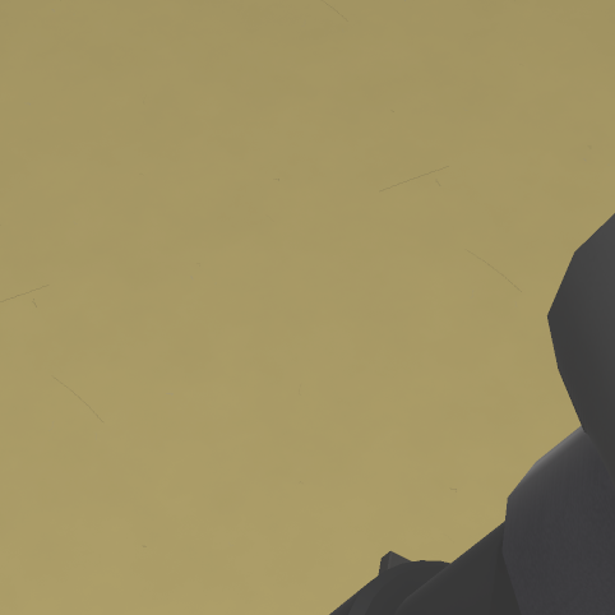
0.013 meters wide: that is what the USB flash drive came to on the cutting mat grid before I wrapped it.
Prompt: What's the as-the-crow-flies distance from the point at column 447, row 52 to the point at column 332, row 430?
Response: The straight-line distance between the point at column 447, row 52 and the point at column 332, row 430 is 0.49 meters.

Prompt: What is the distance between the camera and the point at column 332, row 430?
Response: Along the camera's viewing axis, the point at column 332, row 430 is 1.96 meters out.

